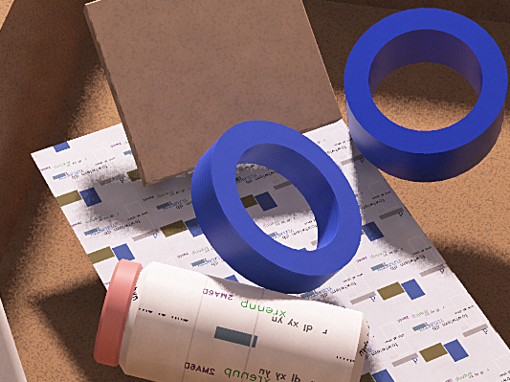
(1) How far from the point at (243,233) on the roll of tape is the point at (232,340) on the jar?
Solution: roughly 64 mm
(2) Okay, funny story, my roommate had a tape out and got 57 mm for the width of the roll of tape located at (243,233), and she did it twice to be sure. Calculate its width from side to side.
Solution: 57 mm
